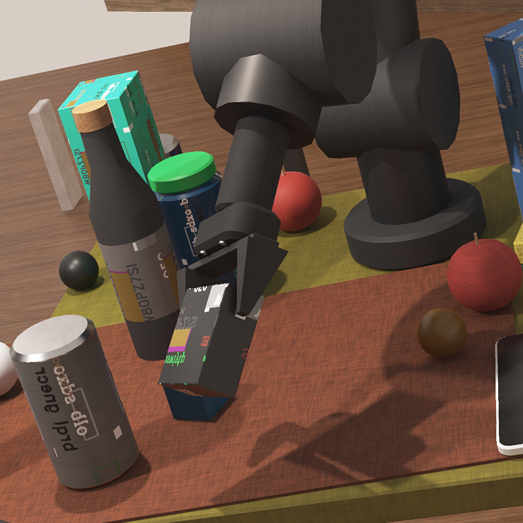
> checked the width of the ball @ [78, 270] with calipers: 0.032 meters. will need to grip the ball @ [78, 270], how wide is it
0.032 meters
